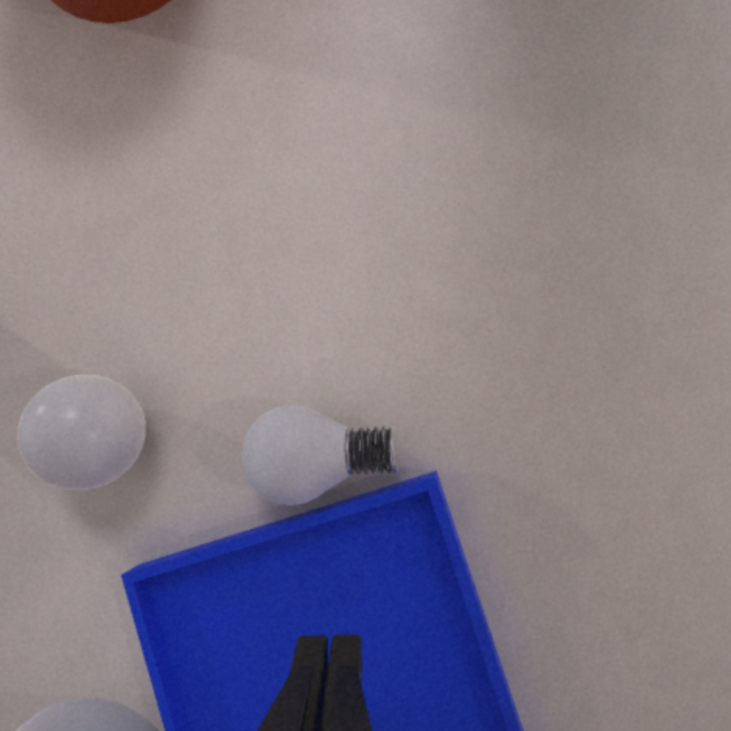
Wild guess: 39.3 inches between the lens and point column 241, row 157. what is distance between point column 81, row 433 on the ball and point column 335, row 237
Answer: 4.6 inches.
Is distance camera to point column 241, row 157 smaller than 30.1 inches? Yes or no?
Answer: Yes.
